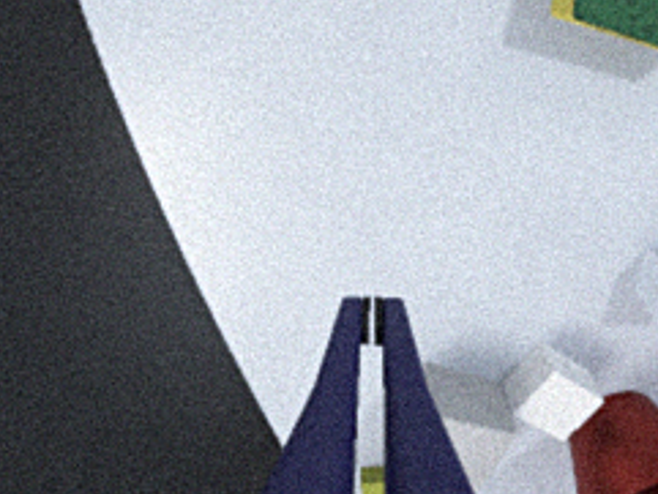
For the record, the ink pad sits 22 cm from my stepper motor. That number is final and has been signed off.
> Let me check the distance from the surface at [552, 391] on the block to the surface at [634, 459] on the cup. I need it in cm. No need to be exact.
6 cm.
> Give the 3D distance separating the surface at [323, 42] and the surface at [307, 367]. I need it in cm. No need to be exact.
18 cm.
